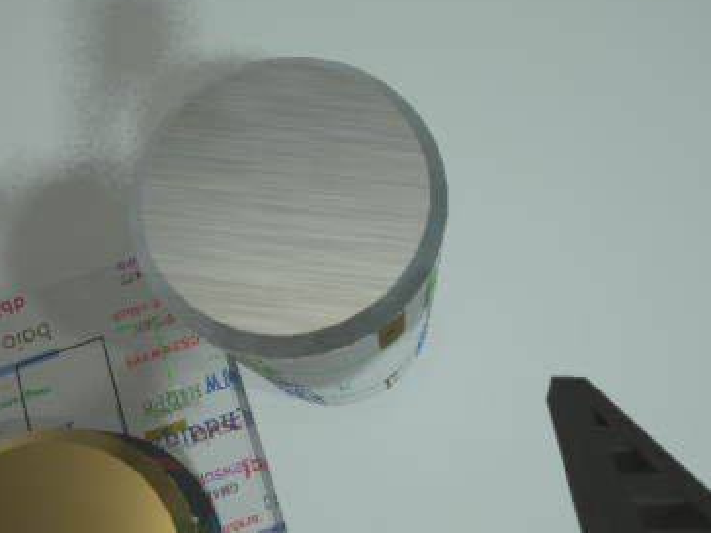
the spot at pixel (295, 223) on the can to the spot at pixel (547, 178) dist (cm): 15.6
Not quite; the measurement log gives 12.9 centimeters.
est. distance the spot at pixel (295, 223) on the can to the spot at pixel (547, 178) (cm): 12.9
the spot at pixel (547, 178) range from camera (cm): 22.8
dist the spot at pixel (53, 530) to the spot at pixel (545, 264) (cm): 14.9
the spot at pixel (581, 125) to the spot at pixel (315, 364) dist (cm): 14.5
